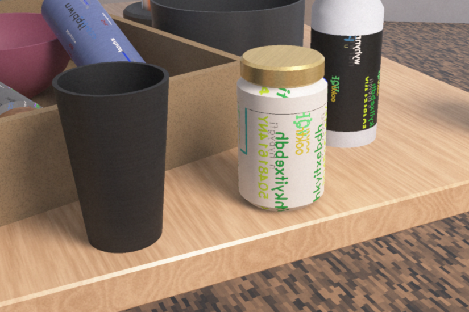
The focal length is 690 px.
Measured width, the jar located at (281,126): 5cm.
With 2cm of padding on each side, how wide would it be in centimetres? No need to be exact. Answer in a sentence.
Going by the figure you gave, it's 9cm.

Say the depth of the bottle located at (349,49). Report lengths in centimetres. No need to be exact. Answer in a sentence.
The depth is 46cm.

